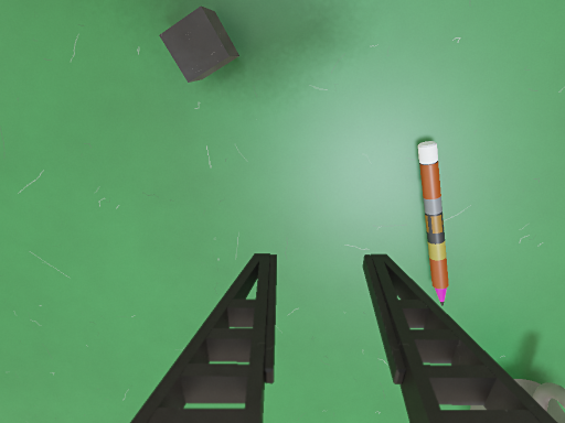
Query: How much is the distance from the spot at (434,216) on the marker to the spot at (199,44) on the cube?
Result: Close to 17.8 centimetres.
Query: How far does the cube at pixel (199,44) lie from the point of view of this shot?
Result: Looks like 20.8 centimetres.
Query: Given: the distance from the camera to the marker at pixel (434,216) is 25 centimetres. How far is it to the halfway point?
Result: That would be 12.5 centimetres.
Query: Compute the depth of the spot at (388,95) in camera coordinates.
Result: The camera is 23.4 centimetres from the spot at (388,95).
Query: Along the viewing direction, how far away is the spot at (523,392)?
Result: 6.7 centimetres from the camera.
